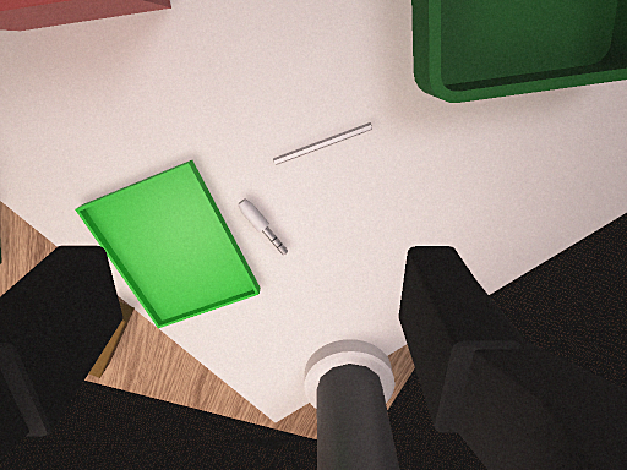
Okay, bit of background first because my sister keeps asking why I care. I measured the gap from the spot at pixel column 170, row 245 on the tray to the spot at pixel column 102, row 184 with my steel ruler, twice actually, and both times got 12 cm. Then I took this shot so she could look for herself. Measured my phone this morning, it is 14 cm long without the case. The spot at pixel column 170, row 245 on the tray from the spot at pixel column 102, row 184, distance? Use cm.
12
